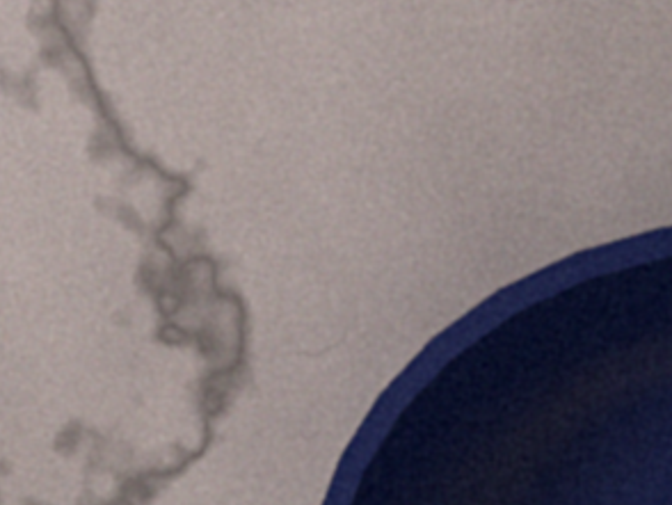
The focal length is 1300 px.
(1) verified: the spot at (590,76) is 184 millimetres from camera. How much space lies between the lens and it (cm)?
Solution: 18.4 centimeters
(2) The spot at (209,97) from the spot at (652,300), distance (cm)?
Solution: Roughly 7.4 centimeters
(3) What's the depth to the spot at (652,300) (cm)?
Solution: Roughly 17.2 centimeters
